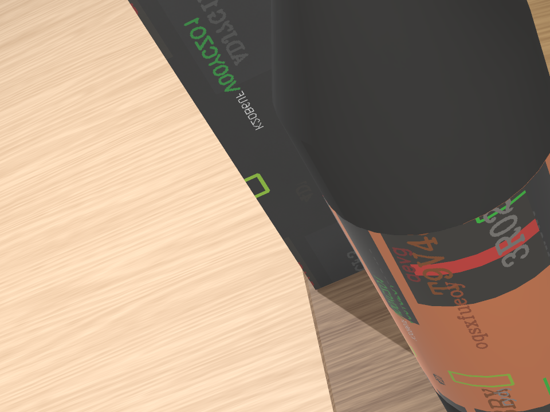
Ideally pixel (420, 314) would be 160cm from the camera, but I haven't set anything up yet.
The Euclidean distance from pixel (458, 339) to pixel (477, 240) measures 5cm.
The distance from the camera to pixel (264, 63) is 38cm.
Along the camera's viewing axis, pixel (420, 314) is 31cm out.
